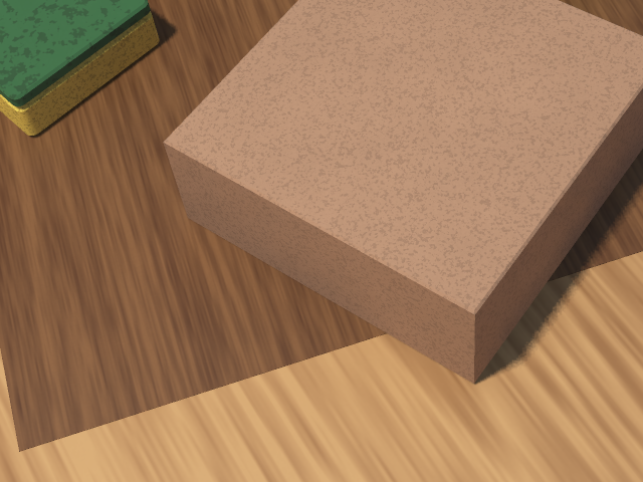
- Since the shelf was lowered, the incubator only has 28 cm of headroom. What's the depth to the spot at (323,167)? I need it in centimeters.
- approx. 39.2 cm
